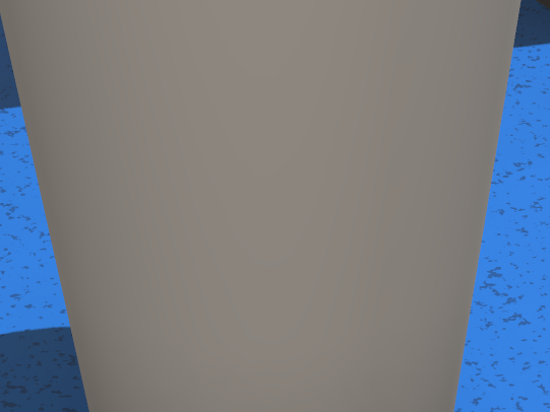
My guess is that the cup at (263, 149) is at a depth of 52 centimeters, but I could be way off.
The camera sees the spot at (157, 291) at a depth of 27.8 centimeters.
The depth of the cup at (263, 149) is 26.1 centimeters.
